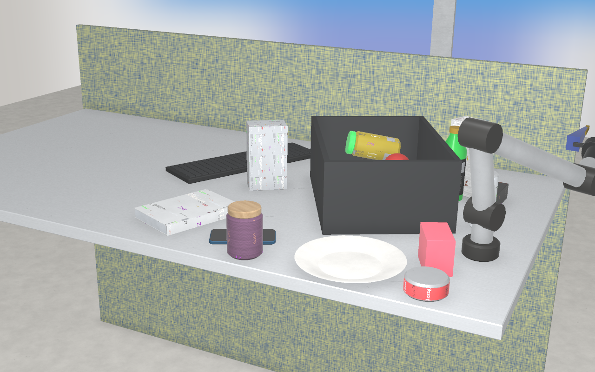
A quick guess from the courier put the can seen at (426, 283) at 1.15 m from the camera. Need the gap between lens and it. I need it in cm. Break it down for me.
Real span ≈ 8.4 cm
Opposite edges: (403, 282), (449, 285)
Span in the image = √((449 − 403)² + (285 − 282)²) = 46 px
Focal length ≈ 750 px
Distance = focal length × real span / span in the image = 750 × 8.4 / 46 = 137.0 cm
